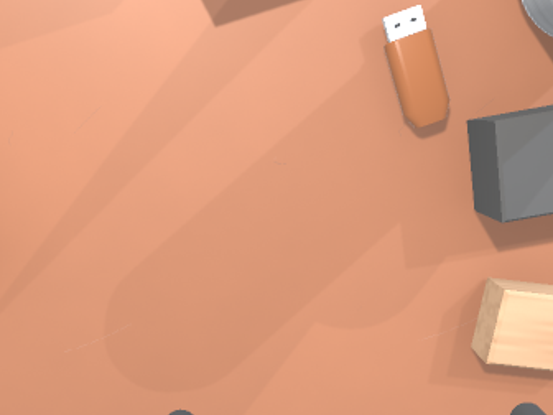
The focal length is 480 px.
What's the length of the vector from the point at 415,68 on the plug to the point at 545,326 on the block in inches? 4.5
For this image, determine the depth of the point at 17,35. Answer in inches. 7.1
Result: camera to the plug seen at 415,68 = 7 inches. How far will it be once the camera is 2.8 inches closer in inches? 4.2
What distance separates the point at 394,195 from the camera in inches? 7.7
